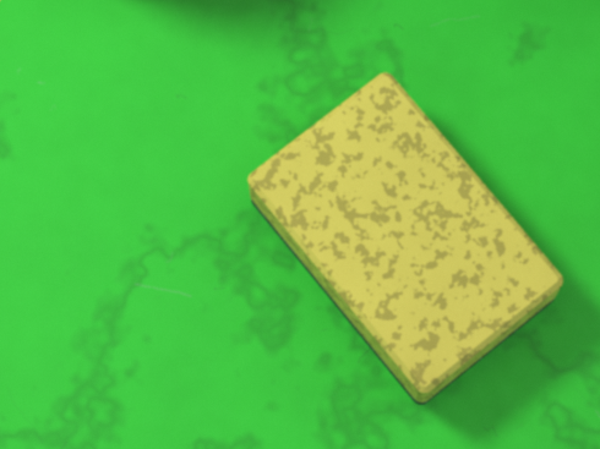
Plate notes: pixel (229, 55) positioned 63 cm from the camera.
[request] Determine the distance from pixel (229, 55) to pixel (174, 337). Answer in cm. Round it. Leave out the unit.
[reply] 9
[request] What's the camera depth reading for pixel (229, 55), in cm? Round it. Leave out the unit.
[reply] 63
